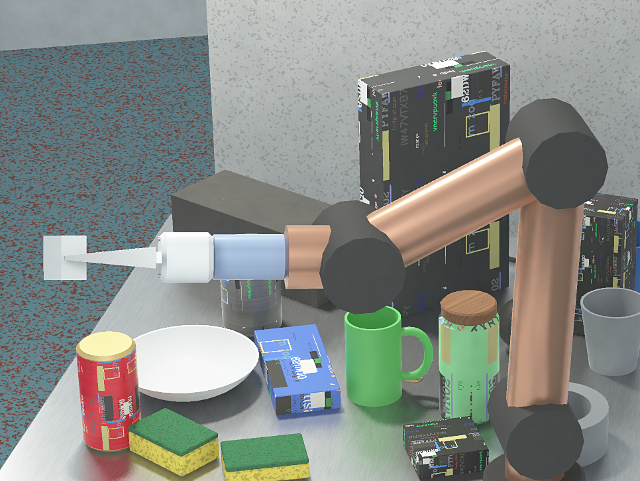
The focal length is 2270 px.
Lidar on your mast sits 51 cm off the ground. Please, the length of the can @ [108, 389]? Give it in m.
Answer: 0.13 meters.
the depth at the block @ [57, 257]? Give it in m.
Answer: 2.2 meters.
